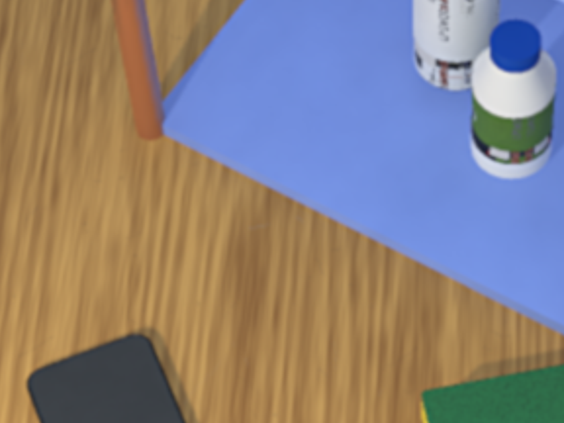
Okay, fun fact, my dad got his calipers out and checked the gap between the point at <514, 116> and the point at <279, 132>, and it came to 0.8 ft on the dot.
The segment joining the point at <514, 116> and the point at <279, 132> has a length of 0.8 ft.
